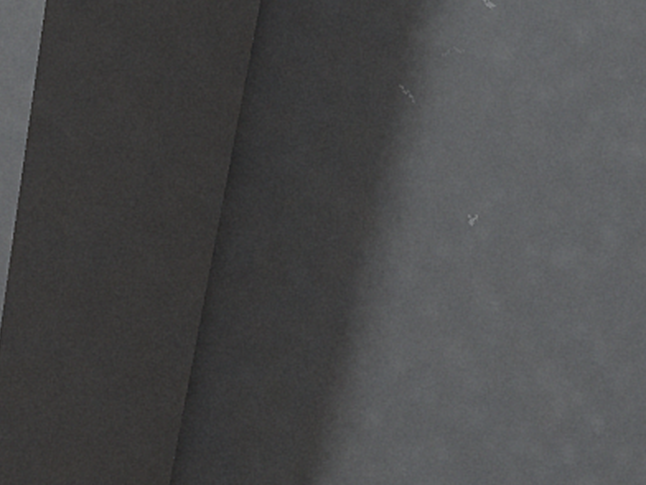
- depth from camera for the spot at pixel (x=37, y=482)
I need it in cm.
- approximately 23.6 cm
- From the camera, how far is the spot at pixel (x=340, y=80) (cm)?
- approximately 21.8 cm
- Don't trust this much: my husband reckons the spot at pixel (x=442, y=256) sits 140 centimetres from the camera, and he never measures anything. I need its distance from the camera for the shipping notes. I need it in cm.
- approximately 21.4 cm
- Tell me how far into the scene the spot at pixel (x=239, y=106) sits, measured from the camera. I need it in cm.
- approximately 22.7 cm
